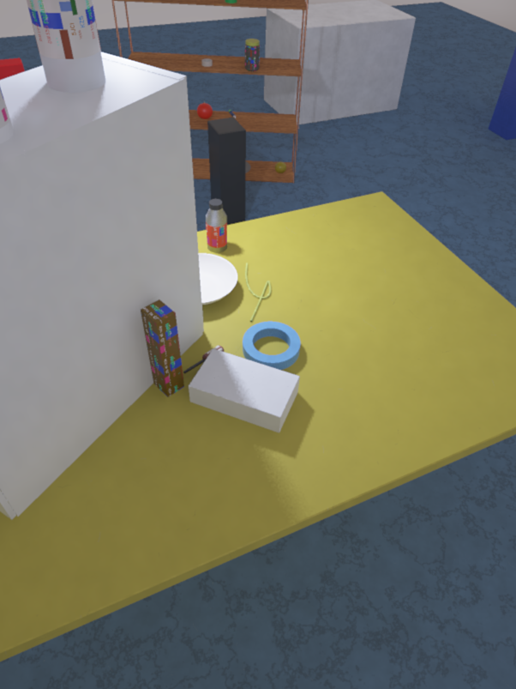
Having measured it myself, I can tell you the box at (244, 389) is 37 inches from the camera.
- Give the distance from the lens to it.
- 37 inches
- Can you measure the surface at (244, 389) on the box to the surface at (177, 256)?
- 10.3 inches
